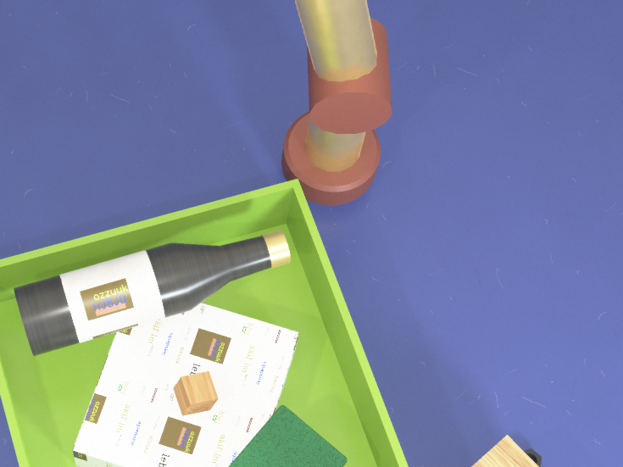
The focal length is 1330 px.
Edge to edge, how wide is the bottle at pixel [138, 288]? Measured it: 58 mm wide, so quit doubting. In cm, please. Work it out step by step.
True size ≈ 5.8 cm, as given
So the width is 5.8 cm.
